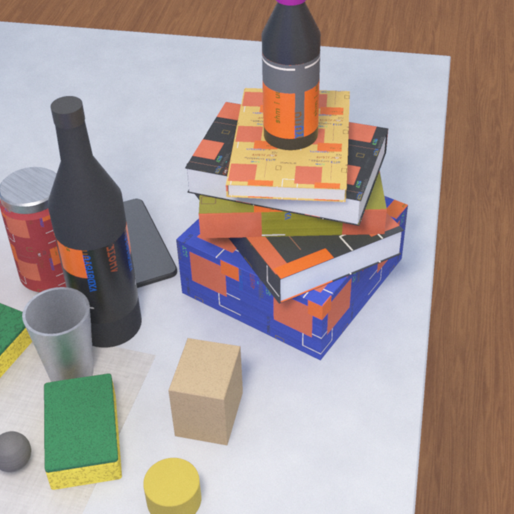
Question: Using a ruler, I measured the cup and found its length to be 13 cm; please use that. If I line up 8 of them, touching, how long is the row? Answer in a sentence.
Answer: Going by the figure you gave, it's 104 cm.

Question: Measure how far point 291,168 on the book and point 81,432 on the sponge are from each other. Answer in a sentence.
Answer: I get 45.4 cm.

